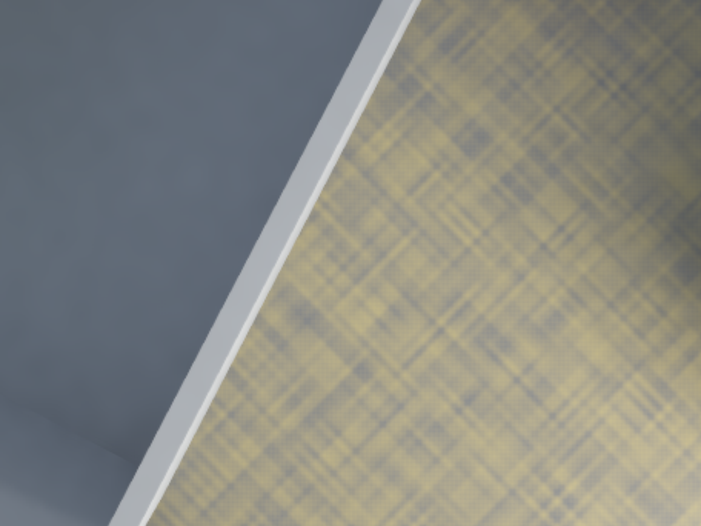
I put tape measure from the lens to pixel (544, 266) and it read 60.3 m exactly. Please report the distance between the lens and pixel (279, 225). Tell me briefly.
It's about 37.8 centimeters away.
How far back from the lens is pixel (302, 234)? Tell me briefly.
Its depth is about 59.8 centimeters.
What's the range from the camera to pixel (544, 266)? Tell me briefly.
60.3 m can't be right. It looks like about 60.3 centimeters.
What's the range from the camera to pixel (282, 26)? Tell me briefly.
It's roughly 59.6 centimeters from the lens.
